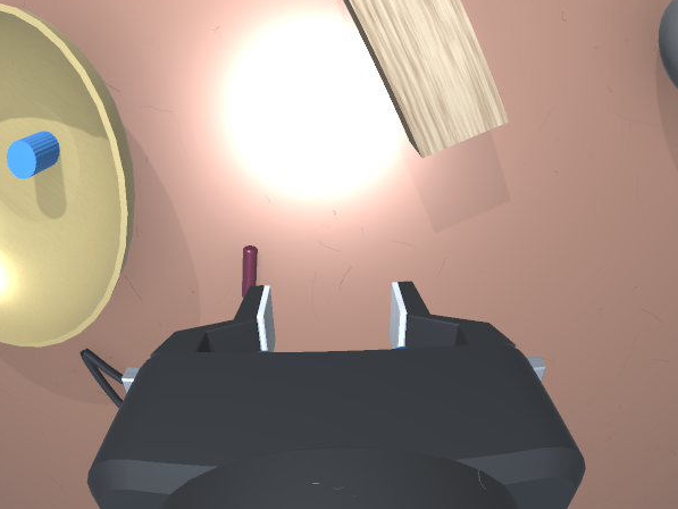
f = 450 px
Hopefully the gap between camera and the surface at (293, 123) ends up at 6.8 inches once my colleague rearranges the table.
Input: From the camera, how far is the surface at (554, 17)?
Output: 7.3 inches
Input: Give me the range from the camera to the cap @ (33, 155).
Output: 7.3 inches
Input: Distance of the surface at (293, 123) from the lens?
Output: 8.3 inches
